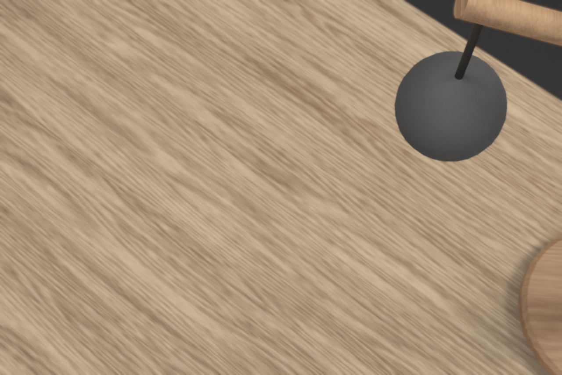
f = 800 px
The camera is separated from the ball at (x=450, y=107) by 0.291 metres.
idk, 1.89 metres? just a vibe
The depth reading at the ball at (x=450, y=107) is 0.291 metres.
